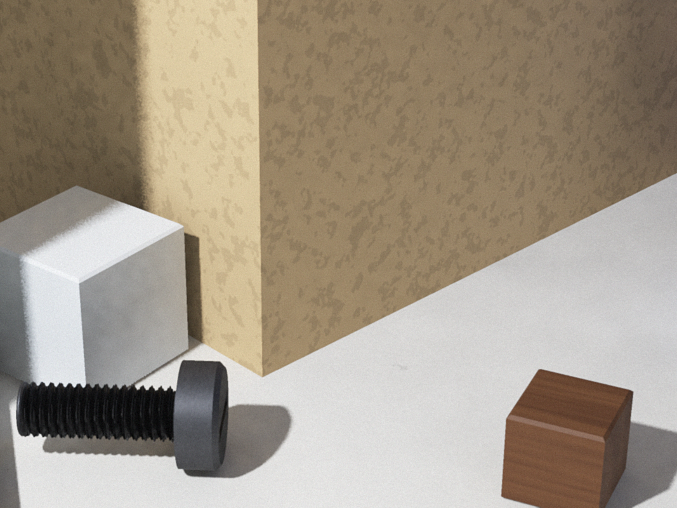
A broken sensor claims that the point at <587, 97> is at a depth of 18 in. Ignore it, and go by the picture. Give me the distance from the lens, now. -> 17.9 in
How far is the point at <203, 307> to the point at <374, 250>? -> 1.7 in
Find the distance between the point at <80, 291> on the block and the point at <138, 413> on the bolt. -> 1.2 in
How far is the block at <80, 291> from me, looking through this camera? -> 14.7 in
